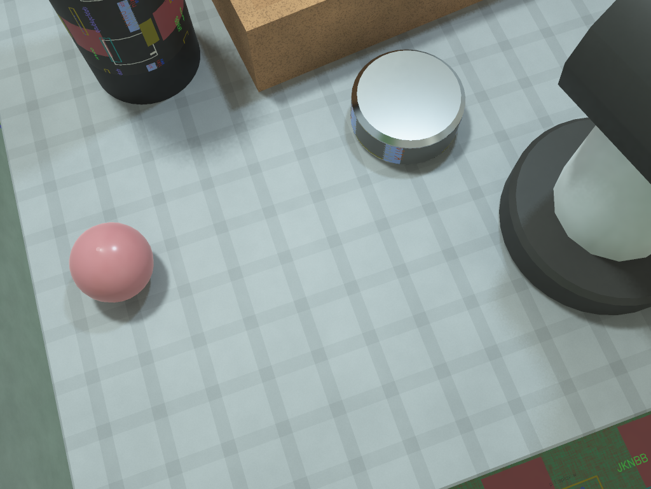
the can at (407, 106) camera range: 46 cm.
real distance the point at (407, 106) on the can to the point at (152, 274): 22 cm.
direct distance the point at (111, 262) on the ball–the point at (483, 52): 34 cm.
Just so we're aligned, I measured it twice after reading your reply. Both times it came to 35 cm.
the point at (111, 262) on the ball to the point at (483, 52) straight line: 35 cm.
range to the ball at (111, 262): 42 cm.
